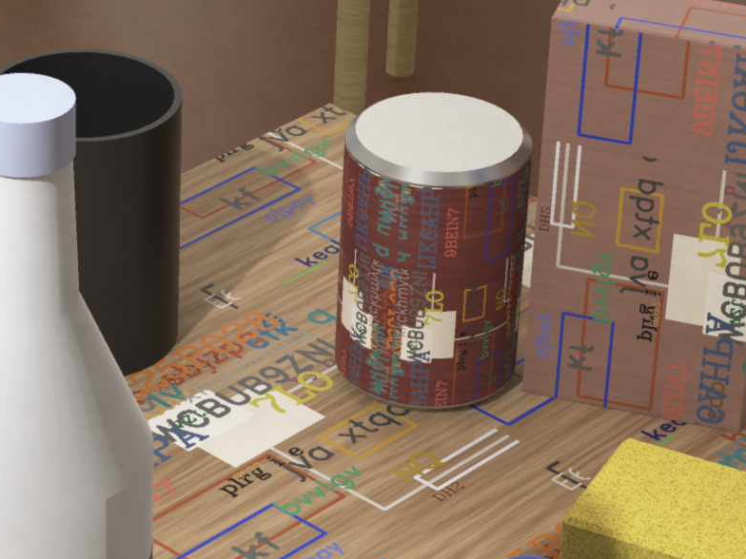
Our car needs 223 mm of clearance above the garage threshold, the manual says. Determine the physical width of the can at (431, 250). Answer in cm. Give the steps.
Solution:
Distance from the camera ≈ 137.0 cm
Opposite edges: (339, 246), (524, 257)
Apparent size = √((524 − 339)² + (257 − 246)²) = 185 px
Focal length ≈ 3460 px
Actual size = distance from the camera × apparent size / focal length = 137.0 × 185 / 3460 = 7.3 cm
